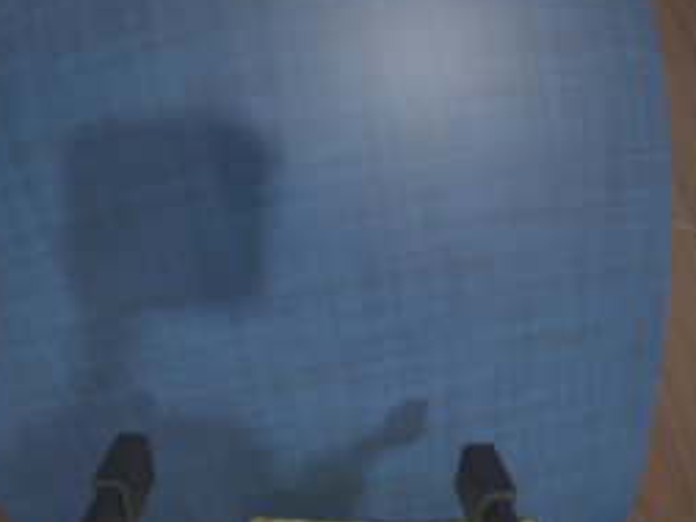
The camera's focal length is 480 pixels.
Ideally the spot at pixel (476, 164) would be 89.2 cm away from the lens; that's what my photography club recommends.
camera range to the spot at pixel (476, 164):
10.6 cm
